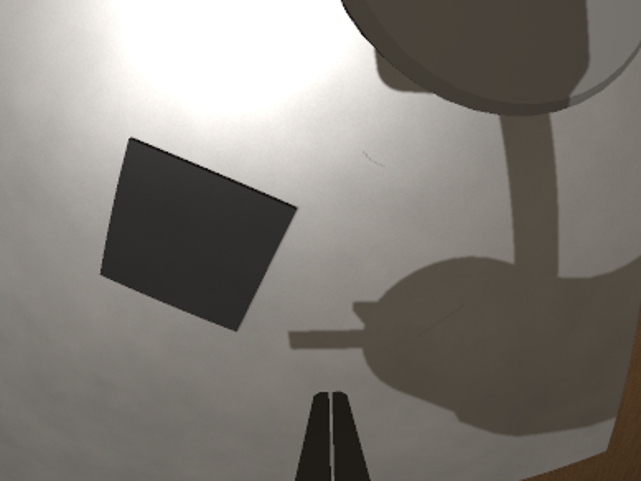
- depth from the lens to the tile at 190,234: 0.146 m
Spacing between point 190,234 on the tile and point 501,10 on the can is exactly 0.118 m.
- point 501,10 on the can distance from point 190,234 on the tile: 0.118 m
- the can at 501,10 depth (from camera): 0.077 m
